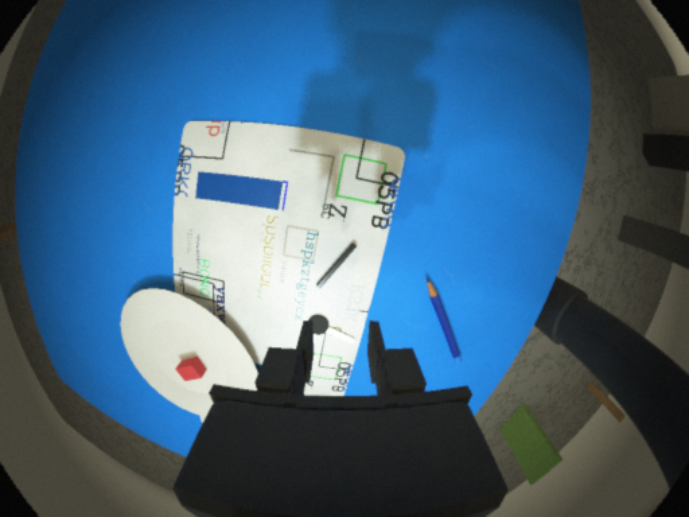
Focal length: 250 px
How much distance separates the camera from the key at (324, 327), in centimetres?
About 24.7 cm from the camera.
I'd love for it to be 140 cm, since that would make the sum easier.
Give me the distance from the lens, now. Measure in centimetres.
It's roughly 24.7 cm from the lens.
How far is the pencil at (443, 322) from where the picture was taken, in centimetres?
Estimated at 24.8 cm.
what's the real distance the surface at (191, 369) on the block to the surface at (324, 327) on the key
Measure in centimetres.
They're about 17.7 cm apart.
